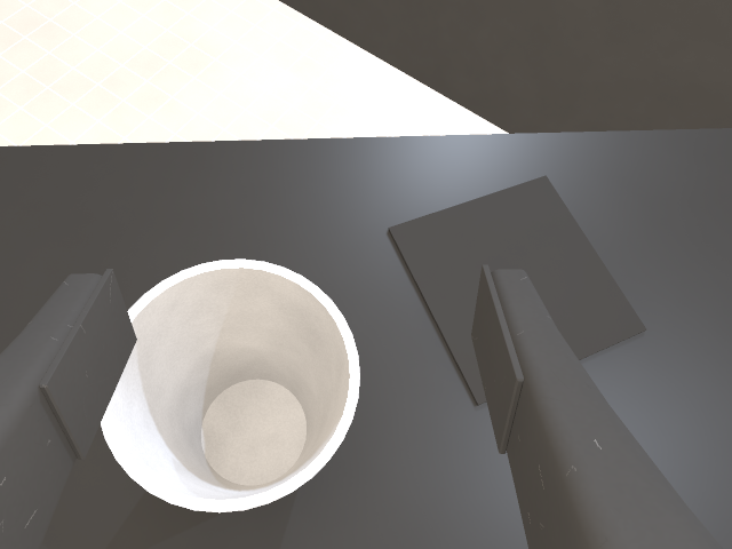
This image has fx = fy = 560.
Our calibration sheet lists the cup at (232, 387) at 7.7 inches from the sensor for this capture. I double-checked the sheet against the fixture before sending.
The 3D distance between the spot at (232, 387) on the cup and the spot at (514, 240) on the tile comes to 5 inches.
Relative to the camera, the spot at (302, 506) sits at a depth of 7.3 inches.
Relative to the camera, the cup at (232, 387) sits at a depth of 7.7 inches.
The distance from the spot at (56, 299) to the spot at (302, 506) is 5.5 inches.
